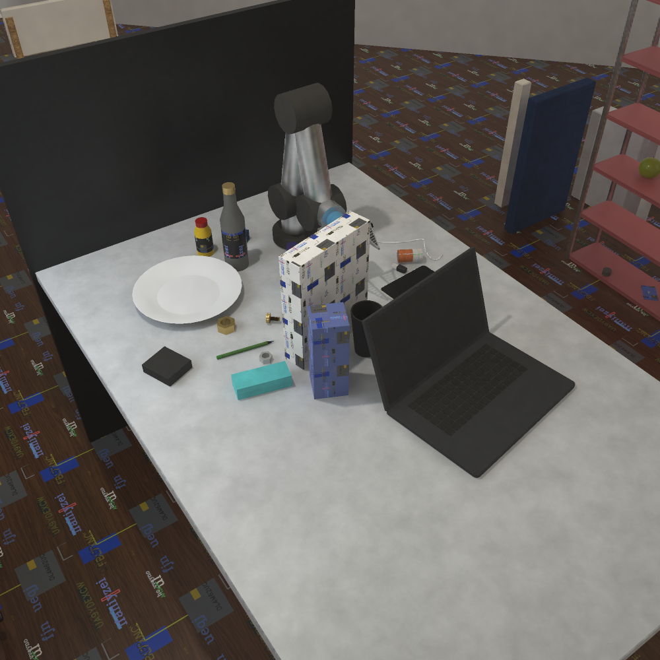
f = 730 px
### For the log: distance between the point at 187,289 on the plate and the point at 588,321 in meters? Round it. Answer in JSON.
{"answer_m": 1.6}

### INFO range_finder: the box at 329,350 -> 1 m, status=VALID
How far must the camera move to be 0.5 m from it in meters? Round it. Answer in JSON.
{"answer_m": 0.5}

